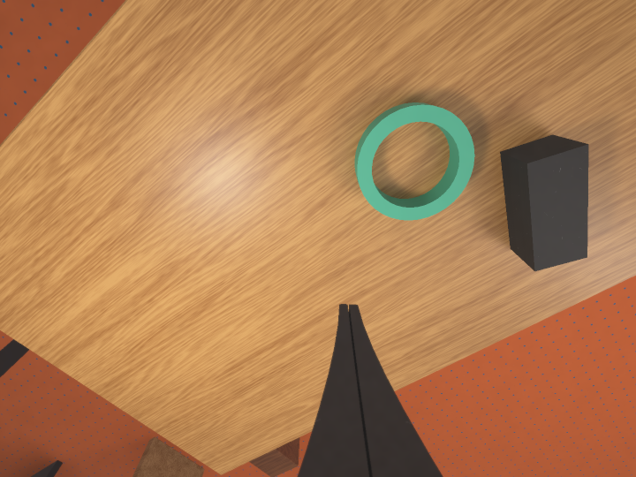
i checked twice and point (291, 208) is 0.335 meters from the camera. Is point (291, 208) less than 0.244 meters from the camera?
nope
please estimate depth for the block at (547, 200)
0.282 meters
